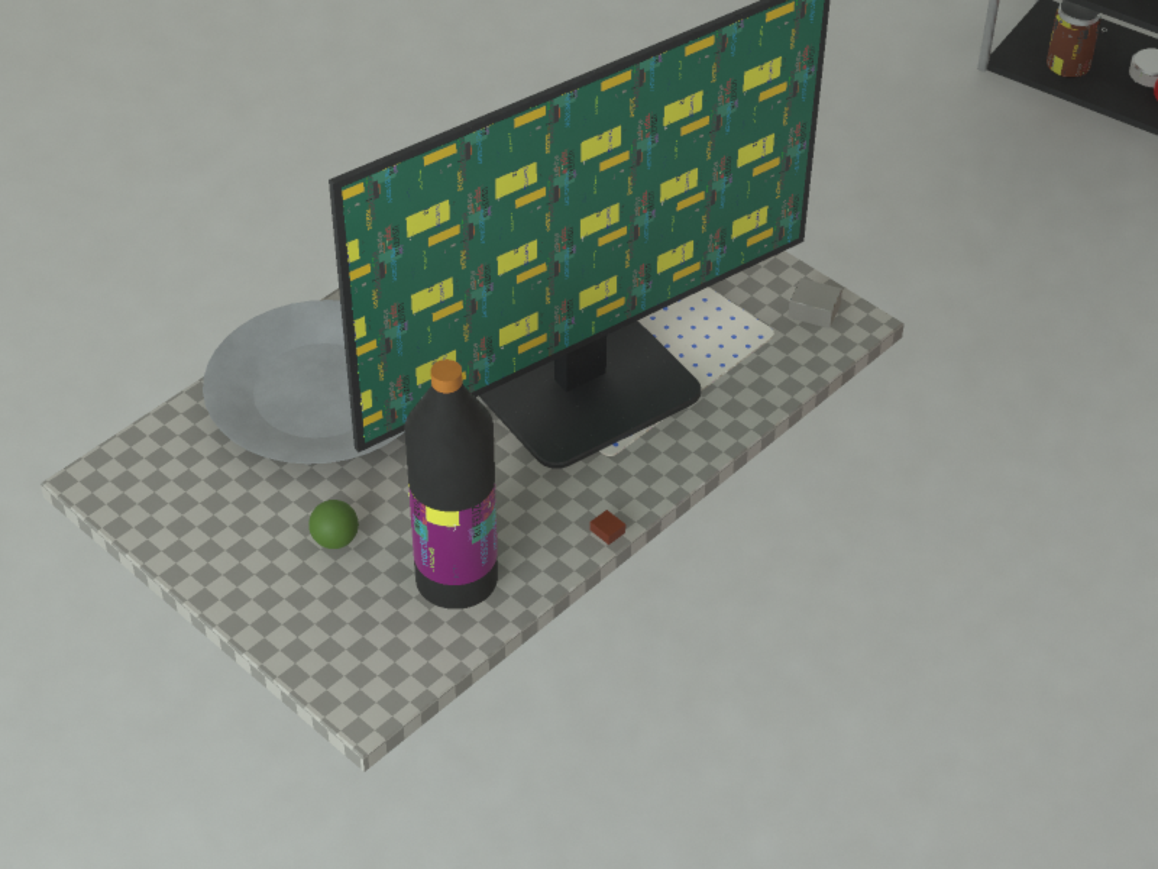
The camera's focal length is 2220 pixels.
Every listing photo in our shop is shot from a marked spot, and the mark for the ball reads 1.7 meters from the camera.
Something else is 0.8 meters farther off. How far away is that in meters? It works out to 2.5 meters.
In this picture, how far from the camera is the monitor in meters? That's 1.7 meters.
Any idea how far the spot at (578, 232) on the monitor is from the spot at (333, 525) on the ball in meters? It comes to 0.29 meters.
